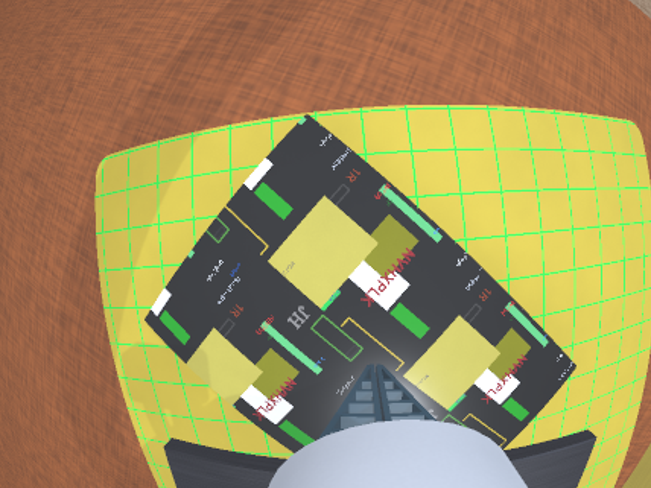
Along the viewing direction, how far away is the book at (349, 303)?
I'd say 16.3 cm.
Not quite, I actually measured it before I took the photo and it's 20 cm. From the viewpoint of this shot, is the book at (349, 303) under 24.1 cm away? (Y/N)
Y.
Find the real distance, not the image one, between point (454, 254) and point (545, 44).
Straight line: 22.6 cm.
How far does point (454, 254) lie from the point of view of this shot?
19.4 cm.
